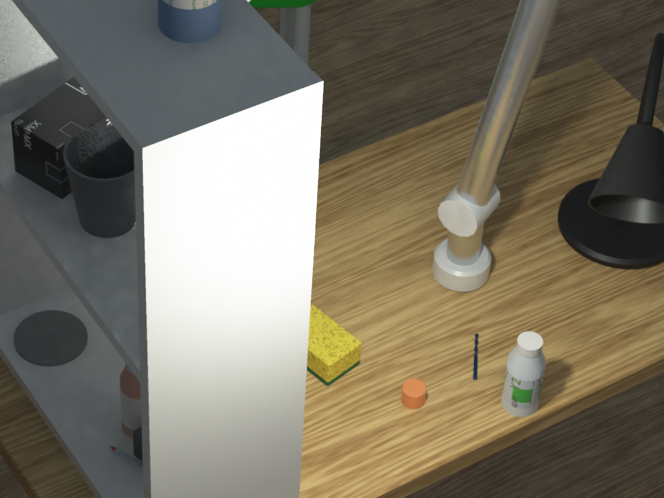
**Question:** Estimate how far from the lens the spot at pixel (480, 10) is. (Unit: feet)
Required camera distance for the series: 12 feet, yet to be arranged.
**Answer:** 14.2 feet

